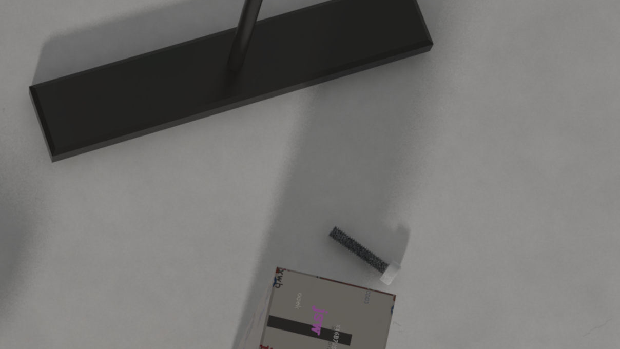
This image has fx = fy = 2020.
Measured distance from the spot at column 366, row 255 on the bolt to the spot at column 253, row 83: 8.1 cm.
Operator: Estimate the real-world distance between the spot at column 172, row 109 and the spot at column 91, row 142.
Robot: Approx. 3.4 cm.
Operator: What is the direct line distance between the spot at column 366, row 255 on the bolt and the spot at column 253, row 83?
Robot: 8.1 cm.
